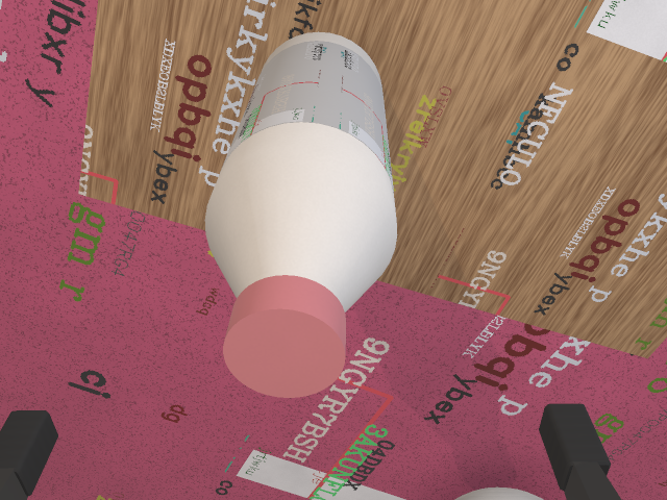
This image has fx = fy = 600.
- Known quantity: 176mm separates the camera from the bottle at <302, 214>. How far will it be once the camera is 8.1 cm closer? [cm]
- 9.5 cm
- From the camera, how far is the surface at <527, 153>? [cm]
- 33.4 cm
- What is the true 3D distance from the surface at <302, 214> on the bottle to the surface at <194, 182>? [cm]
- 19.2 cm
